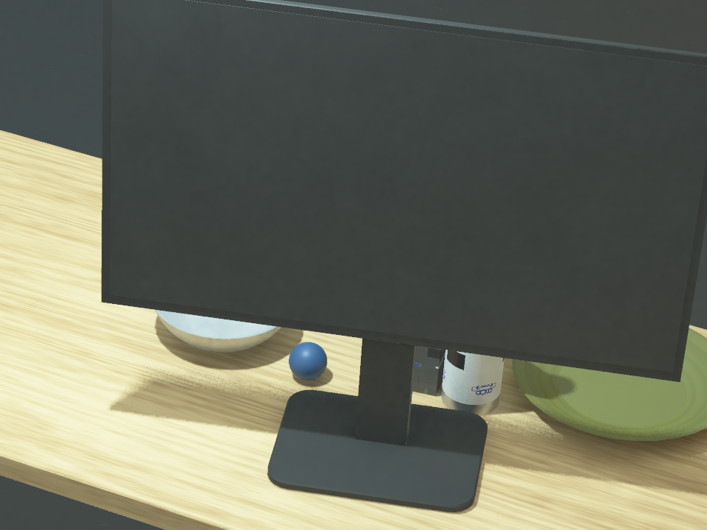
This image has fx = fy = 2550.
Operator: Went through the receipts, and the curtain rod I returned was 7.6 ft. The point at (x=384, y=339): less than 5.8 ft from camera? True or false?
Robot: false
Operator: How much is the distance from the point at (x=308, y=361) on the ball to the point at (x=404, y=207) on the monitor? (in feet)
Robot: 1 ft
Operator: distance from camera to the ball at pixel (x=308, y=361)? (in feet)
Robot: 9.2 ft
